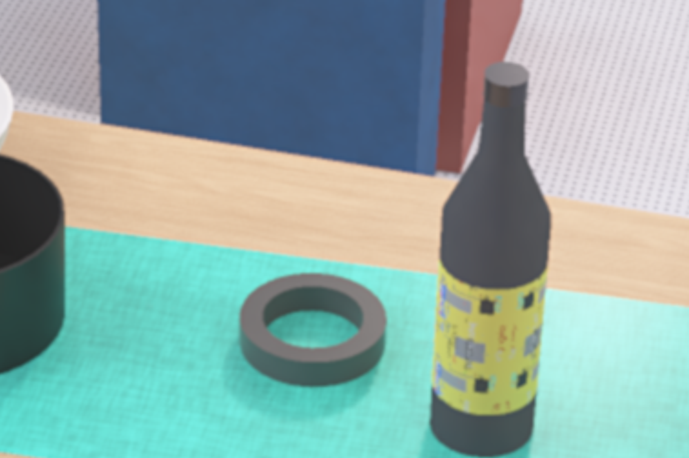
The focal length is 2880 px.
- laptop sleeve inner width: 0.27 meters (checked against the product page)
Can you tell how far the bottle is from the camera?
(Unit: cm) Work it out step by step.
Real size ≈ 7.6 cm
Endpoints: (438, 255), (548, 264)
Size in pixels = √((548 − 438)² + (264 − 255)²) = 110 px
Distance from the camera = focal length × real size / size in pixels = 2880 × 7.6 / 110 = 199.0 cm
